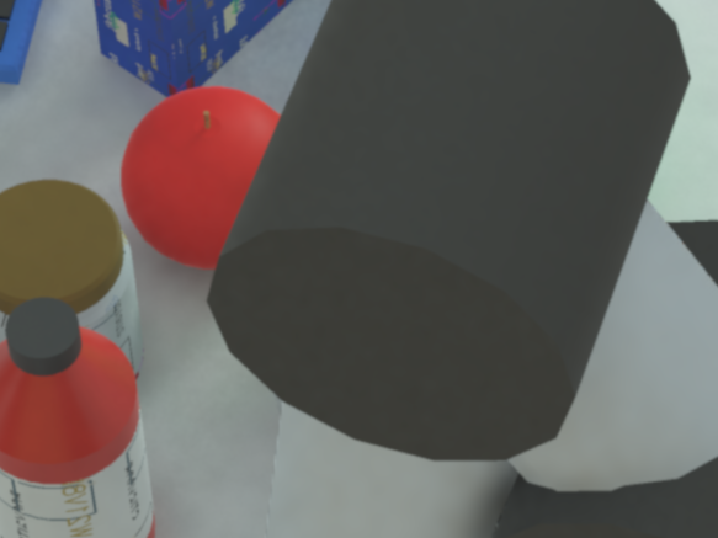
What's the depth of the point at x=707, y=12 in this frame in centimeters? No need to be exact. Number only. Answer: 180
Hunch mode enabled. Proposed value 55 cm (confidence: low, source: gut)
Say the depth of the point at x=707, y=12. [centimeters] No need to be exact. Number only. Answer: 180
